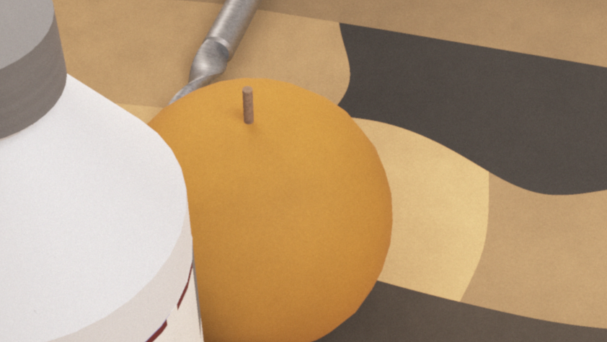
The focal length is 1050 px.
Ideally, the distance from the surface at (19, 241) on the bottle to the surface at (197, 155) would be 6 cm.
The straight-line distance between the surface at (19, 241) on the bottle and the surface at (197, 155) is 9 cm.
